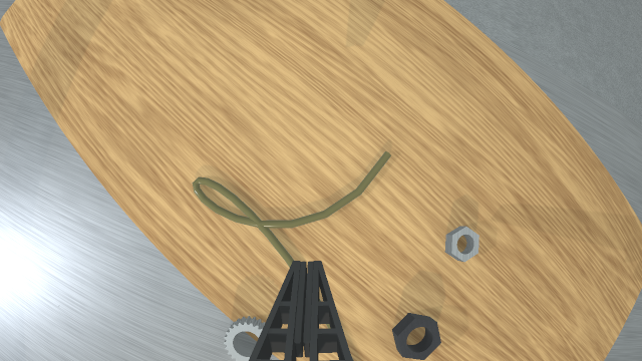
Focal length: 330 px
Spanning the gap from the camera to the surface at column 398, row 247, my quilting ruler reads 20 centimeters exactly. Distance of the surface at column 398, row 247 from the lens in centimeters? 20 cm
